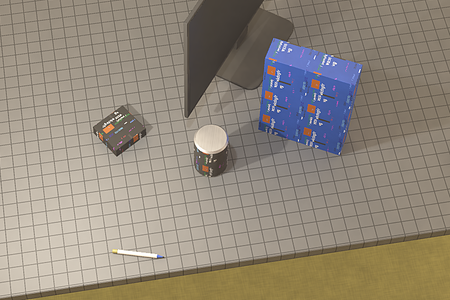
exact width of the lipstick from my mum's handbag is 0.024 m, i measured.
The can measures 0.07 m across.
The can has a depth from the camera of 2.41 m.
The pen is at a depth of 2.4 m.
